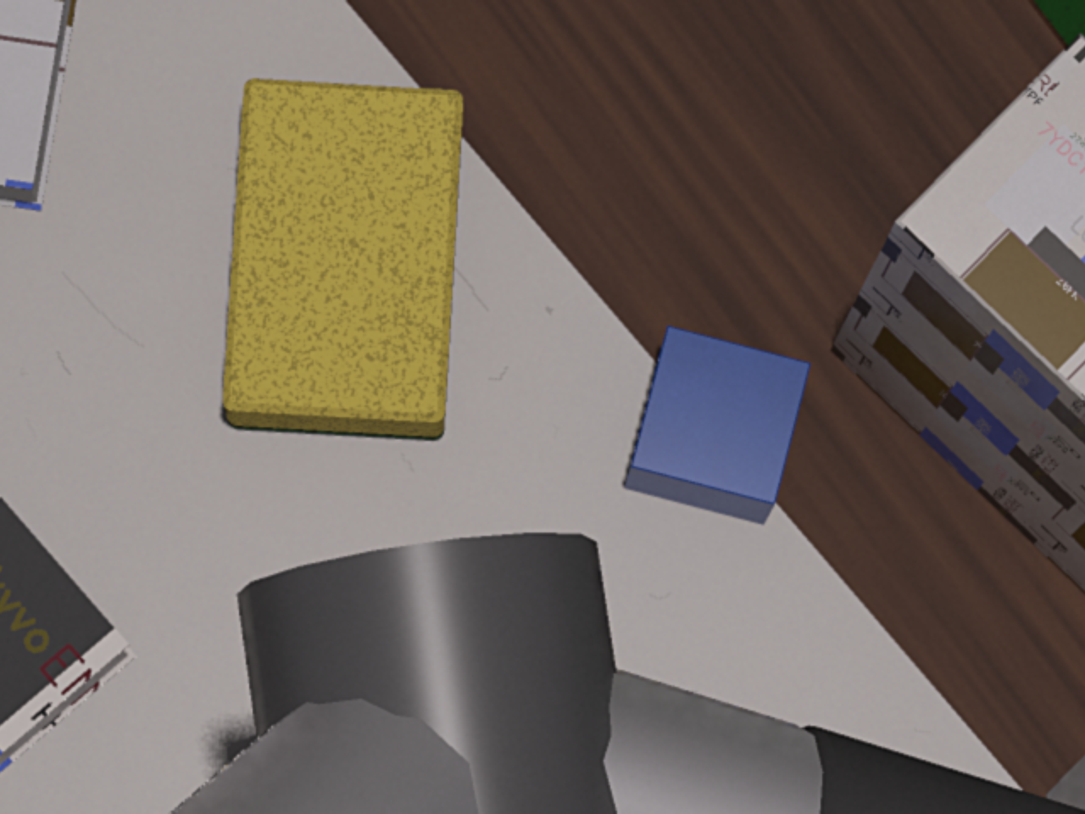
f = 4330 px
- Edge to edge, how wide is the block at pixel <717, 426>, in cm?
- About 3.8 centimetres
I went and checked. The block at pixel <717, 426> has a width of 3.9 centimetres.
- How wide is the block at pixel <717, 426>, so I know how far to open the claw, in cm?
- 3.9 centimetres
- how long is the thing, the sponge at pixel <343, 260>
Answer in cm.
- About 9.4 centimetres
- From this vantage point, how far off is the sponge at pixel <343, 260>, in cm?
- About 115.3 centimetres
